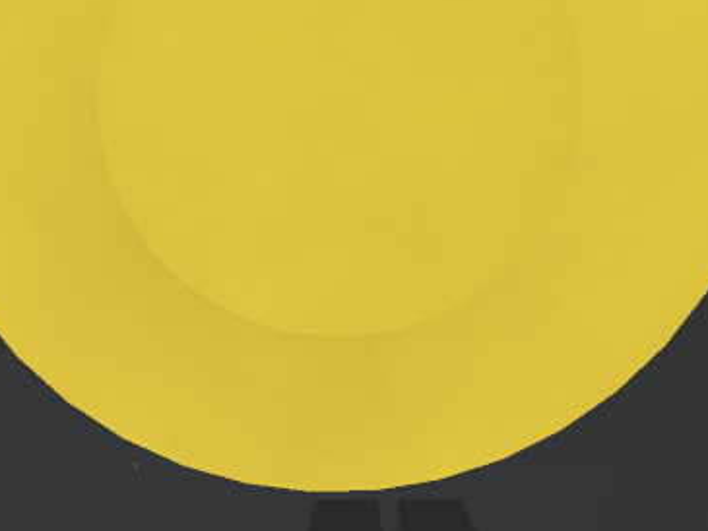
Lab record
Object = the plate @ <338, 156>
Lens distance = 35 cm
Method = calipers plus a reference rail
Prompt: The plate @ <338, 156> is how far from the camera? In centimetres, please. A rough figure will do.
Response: 35 cm.

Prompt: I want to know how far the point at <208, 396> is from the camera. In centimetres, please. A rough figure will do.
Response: Roughly 38 cm.

